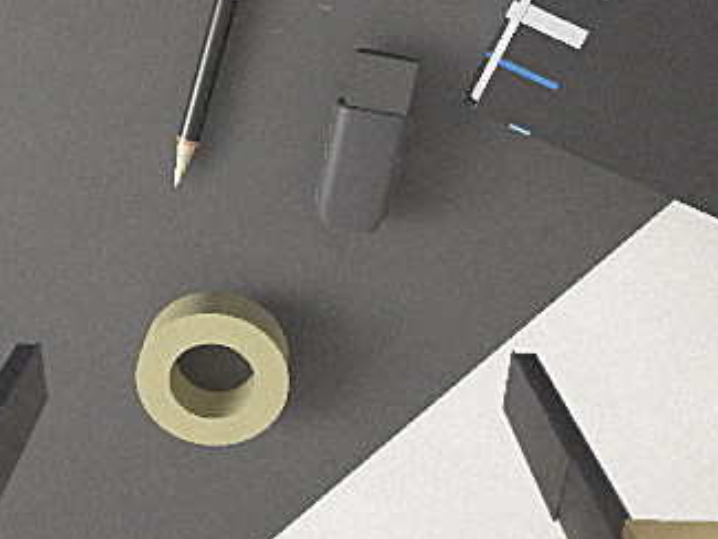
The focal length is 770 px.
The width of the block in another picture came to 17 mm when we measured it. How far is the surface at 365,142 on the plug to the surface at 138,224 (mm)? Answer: ~87 mm.
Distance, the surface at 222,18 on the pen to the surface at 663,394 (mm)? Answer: ~220 mm.
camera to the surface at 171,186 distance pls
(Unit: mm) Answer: ~267 mm.
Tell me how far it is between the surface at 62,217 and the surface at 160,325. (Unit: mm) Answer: ~52 mm.
